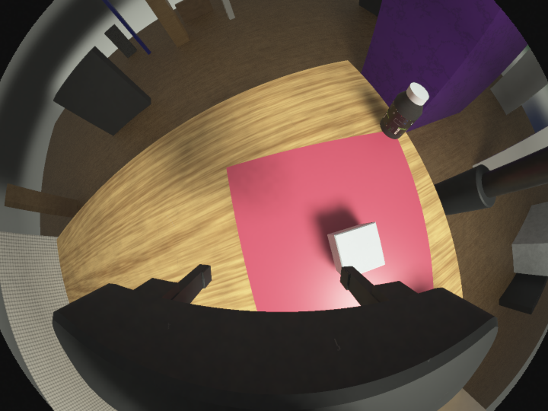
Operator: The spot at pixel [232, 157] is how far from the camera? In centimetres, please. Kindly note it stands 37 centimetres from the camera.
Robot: 37
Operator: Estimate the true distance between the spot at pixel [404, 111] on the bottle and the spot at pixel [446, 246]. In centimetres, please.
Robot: 30.1
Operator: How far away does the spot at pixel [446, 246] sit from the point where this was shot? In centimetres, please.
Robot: 28.2
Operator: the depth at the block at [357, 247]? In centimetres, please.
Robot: 24.8
